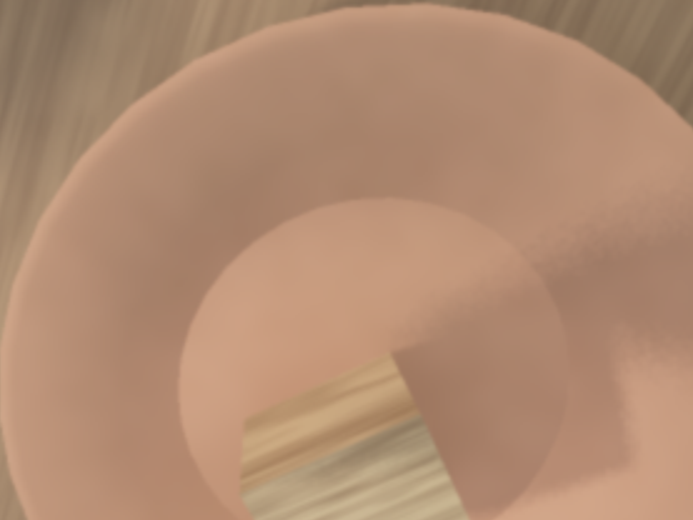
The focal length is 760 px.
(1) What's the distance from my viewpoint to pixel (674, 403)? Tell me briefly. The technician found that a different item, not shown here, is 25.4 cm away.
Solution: The depth is 17.3 cm.
